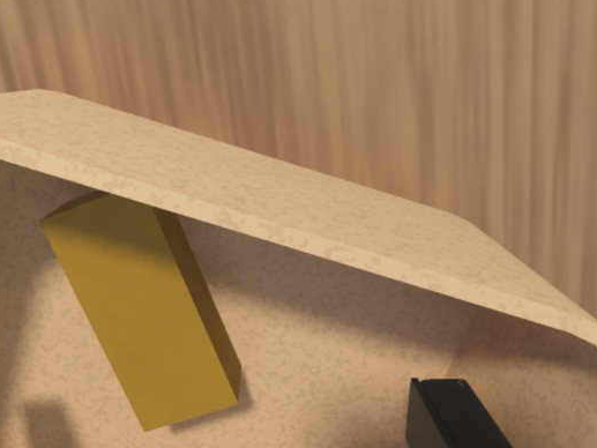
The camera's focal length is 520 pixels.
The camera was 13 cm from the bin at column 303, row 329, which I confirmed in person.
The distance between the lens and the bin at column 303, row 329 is 13 cm.
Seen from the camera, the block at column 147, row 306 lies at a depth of 10.9 cm.
